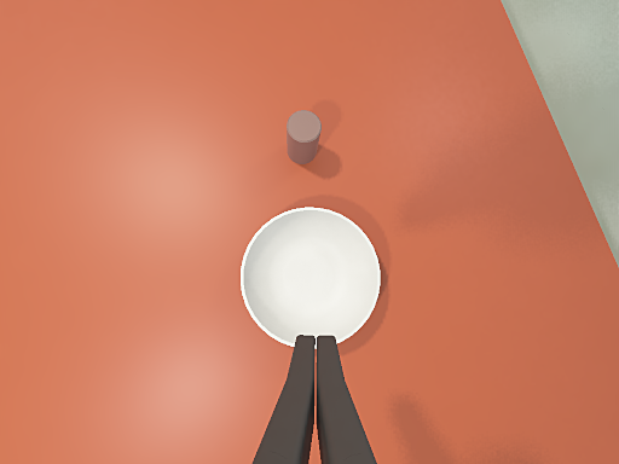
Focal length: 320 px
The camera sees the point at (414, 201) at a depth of 14.8 inches.
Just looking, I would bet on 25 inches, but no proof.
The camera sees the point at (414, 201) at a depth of 14.8 inches.
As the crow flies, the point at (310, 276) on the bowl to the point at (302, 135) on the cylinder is 5.8 inches.
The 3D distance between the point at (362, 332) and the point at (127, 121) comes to 14.2 inches.
